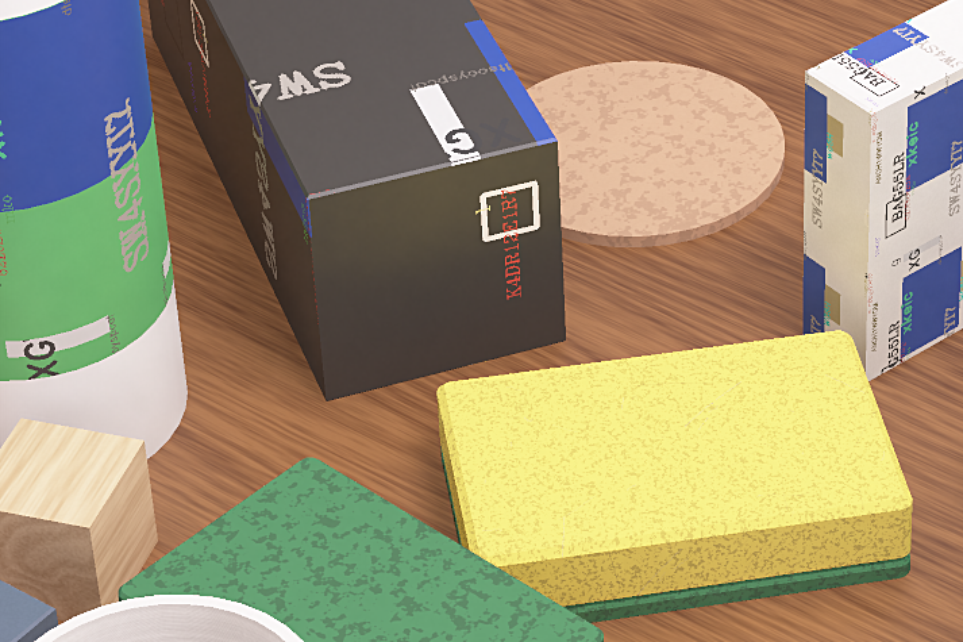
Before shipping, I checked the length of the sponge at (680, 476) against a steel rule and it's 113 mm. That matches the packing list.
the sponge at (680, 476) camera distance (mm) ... 865
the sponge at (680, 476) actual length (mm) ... 113
